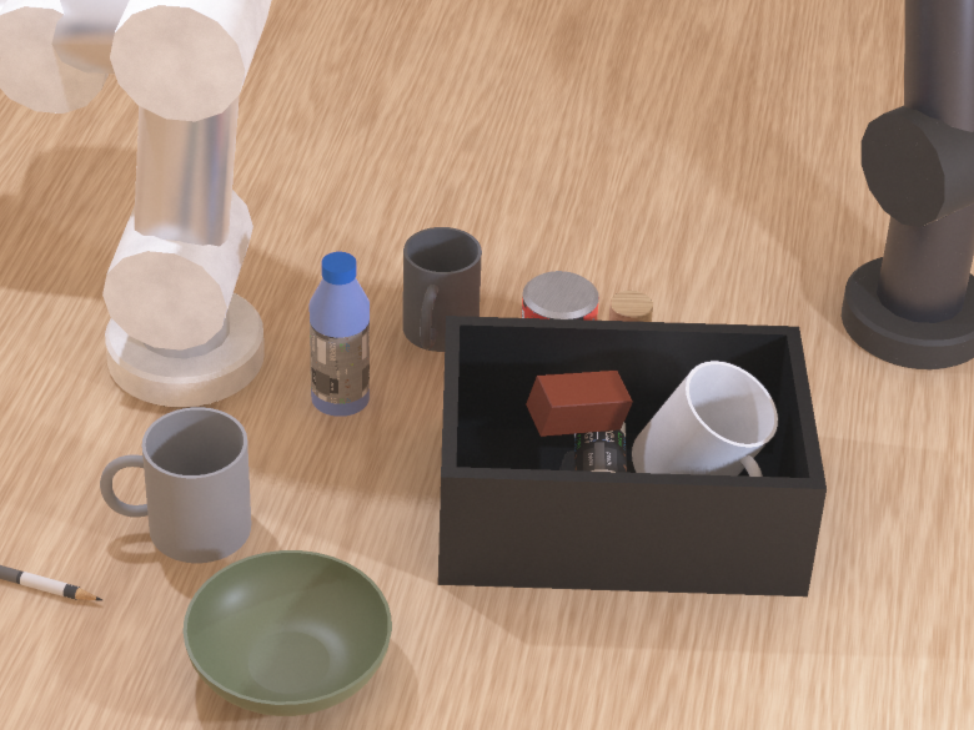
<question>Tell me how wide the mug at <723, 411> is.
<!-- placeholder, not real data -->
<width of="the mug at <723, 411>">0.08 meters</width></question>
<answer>Close to 0.1 meters.</answer>
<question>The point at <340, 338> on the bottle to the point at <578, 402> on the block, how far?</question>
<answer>0.22 meters</answer>
